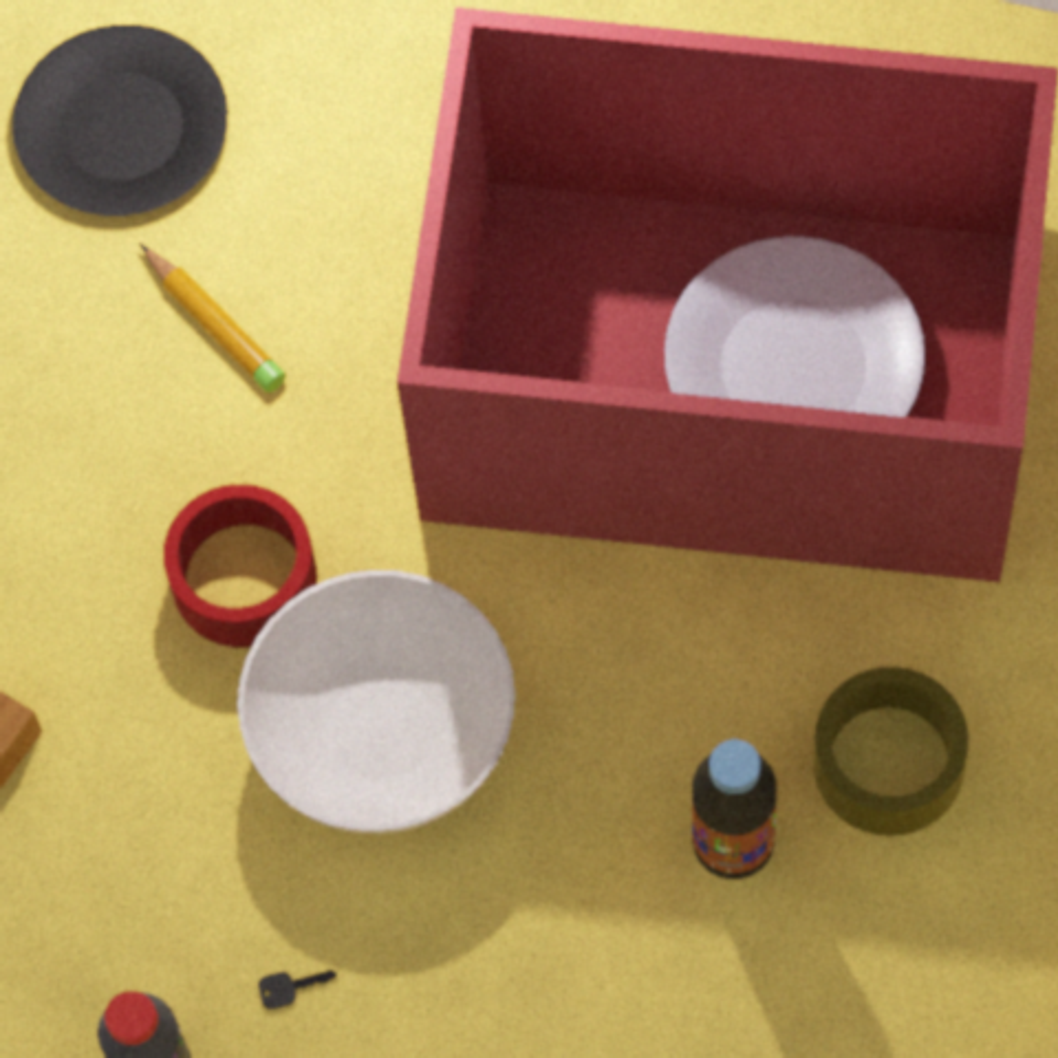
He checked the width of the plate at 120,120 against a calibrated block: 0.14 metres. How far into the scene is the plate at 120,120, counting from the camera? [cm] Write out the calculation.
Actual size ≈ 14.0 cm (from the question)
Opposite edges: (14, 120), (228, 120)
Size in pixels = 228 - 14 = 214 px
Focal length ≈ 4280 px
Distance from the camera = focal length · actual size / size in pixels = 4280 · 14.0 / 214 = 280.0 cm
